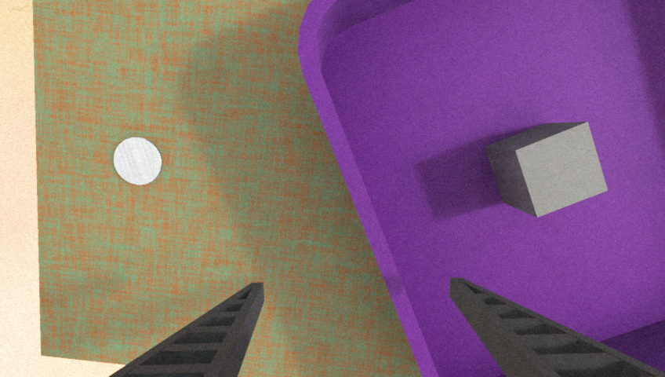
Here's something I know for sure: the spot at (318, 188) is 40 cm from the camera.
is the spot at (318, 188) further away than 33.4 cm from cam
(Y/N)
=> Y
